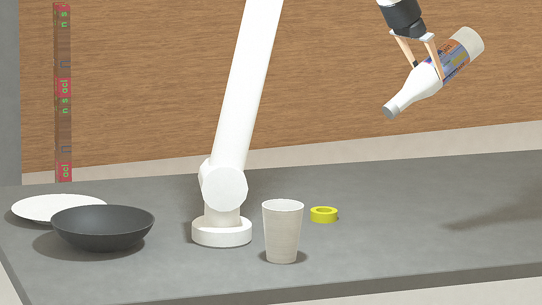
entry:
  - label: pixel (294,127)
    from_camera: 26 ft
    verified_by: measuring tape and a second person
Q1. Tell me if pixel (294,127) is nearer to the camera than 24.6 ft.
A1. no

